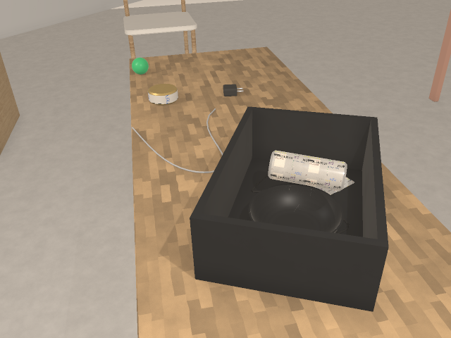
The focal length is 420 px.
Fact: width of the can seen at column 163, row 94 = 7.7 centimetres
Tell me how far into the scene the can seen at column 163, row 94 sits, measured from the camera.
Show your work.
Physical size = 7.7 cm (your figure)
Edges: (148, 94), (177, 94)
Apparent size = 177 - 148 = 29 px
Depth = focal length · physical size / apparent size = 420 · 7.7 / 29 = 111.5 cm
